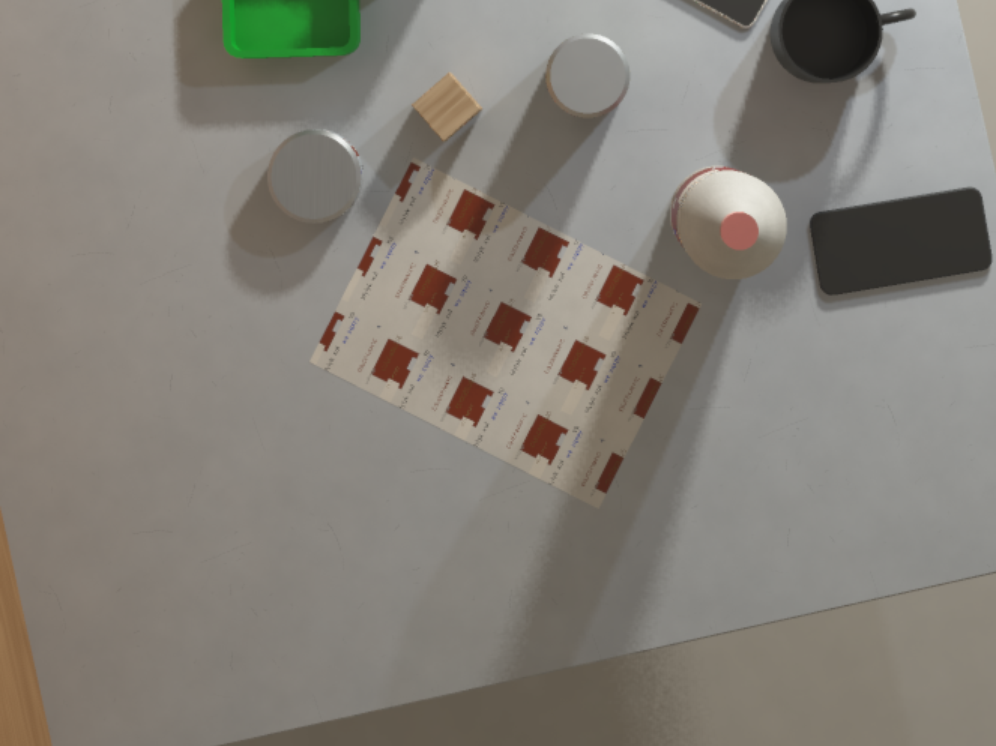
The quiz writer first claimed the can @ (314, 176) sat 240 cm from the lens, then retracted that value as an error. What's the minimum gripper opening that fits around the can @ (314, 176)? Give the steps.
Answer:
Depth ~ 225.8 cm
Edge pixels: (268, 176), (362, 176)
Size in pixels = 362 - 268 = 94 px
Focal length ~ 2500 px
Real size = depth * size in pixels / focal length = 225.8 * 94 / 2500 = 8.5 cm
